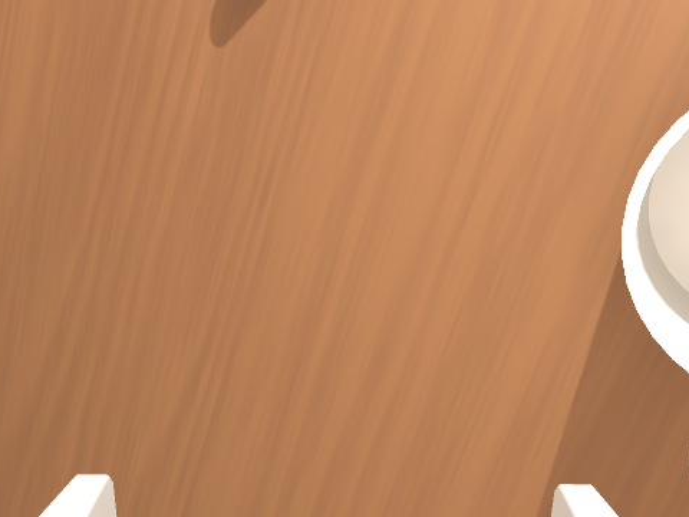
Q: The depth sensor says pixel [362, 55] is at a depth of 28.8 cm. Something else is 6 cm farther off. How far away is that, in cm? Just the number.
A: 34.8
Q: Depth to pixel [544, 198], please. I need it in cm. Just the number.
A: 27
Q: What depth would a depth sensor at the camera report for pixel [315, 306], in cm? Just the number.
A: 31.4
